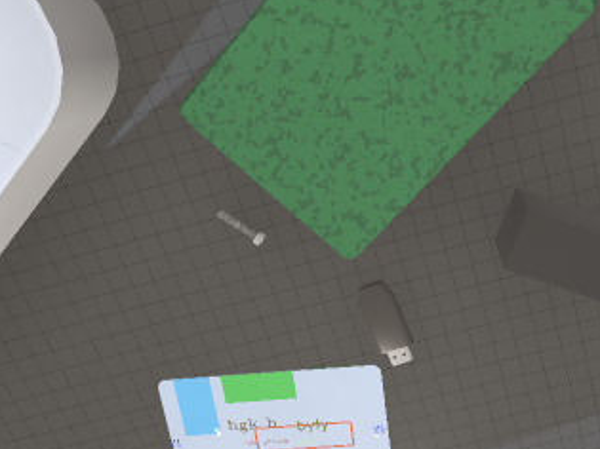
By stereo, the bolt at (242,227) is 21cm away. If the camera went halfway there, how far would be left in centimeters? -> 10.5cm
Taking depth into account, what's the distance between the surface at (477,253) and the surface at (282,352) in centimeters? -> About 7.2cm
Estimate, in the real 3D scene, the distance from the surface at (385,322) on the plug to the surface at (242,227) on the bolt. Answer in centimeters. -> About 5.3cm
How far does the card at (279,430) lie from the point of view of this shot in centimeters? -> About 23cm
